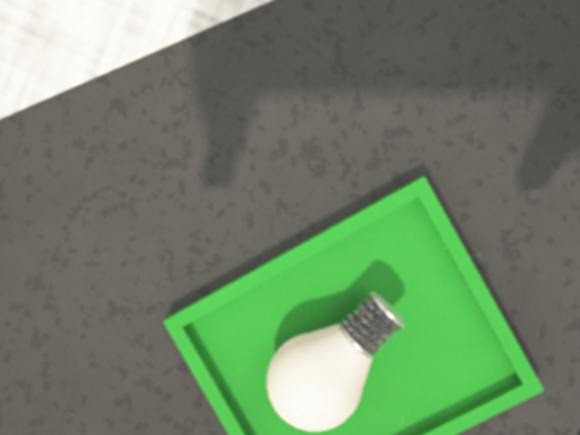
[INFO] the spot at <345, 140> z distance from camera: 26.5 cm
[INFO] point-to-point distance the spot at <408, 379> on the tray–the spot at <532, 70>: 12.2 cm
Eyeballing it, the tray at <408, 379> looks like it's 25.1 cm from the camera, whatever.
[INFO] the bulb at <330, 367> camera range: 23.9 cm
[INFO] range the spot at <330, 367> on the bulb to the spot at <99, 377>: 9.9 cm
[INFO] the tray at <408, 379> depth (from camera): 26.8 cm
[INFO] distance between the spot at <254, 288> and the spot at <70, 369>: 8.2 cm
